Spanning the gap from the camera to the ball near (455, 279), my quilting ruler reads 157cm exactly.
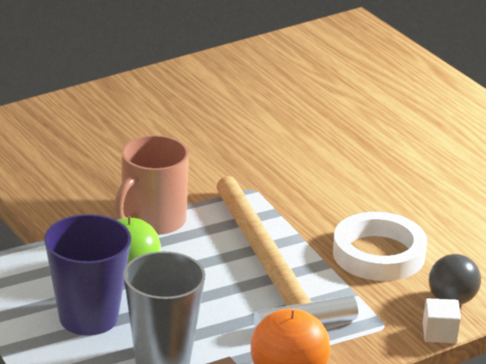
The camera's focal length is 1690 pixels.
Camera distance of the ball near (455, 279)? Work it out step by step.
Depth = 157.0 cm (given)
So the depth is 157.0 cm.
